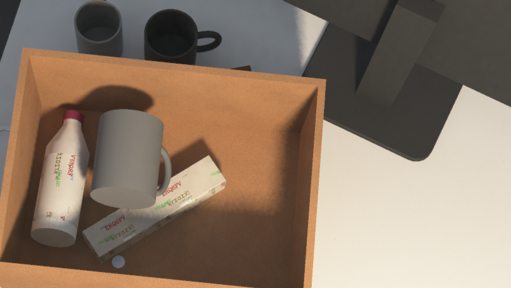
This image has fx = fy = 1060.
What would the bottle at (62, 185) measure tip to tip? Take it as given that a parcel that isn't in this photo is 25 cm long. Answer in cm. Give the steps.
Distance from the camera: about 148.3 cm
Endpoints: (51, 246), (75, 111)
Size in the image = sqrt((75 - 51)^2 + (246 - 111)^2) = 137 px
True size = distance from the camera * size in the image / focal length = 148.3 * 137 / 1060 = 19.2 cm
